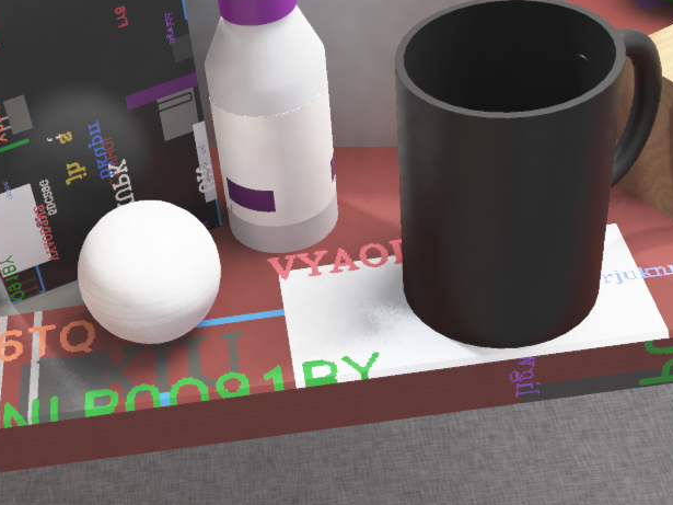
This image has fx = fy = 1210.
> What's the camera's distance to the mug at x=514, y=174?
0.404 m
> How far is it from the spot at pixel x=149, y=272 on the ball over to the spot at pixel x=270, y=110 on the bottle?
0.081 m
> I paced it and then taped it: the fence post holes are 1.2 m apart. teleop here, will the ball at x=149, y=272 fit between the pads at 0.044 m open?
No
